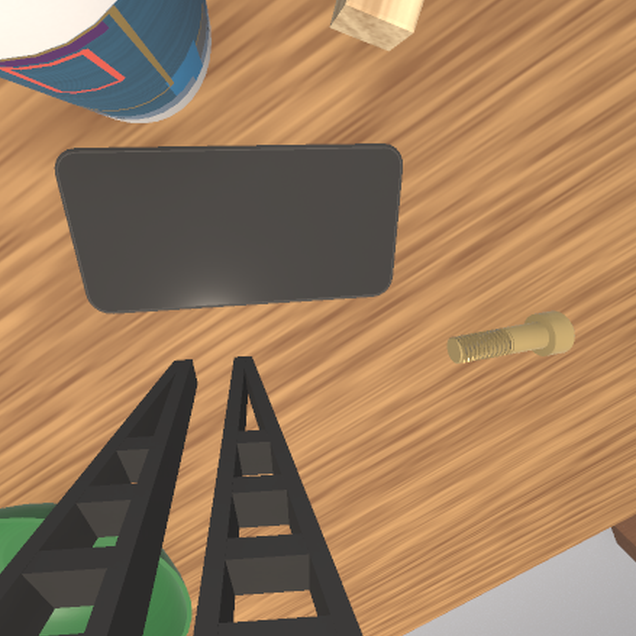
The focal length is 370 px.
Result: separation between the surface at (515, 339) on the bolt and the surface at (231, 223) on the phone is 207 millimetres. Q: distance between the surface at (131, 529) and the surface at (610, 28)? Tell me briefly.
I get 327 millimetres.

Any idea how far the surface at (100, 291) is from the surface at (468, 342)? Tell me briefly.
Straight line: 241 millimetres.

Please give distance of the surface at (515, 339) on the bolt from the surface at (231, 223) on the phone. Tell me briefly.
It's 207 millimetres, as stated.

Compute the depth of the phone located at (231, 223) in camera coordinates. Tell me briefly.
That's 210 millimetres.

